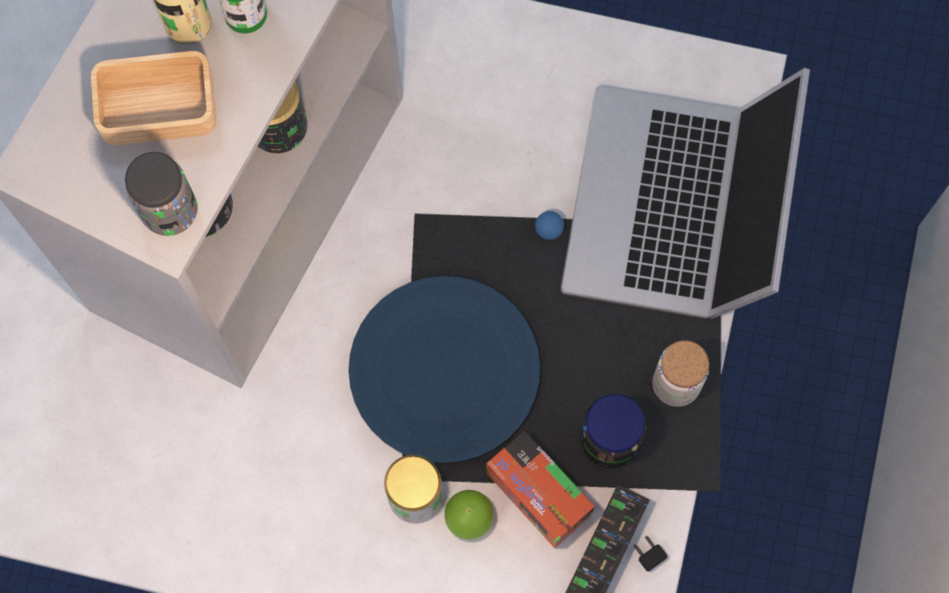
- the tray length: 0.13 meters
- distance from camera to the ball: 2.6 meters
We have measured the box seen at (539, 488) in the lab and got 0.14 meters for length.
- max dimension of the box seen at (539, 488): 0.14 meters
